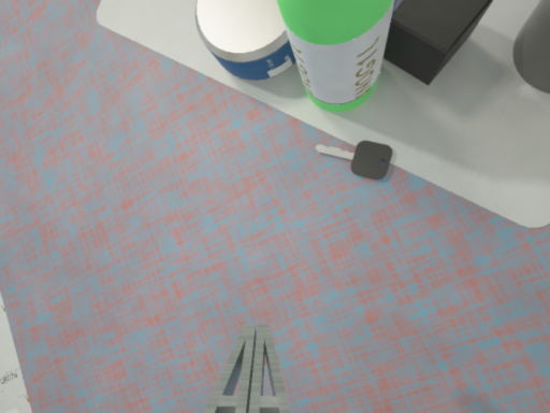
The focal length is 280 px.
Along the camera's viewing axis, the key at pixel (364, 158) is 8 inches out.
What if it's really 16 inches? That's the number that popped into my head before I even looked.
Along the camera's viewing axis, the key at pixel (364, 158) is 8 inches out.
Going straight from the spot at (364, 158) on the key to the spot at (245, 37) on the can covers 5 inches.
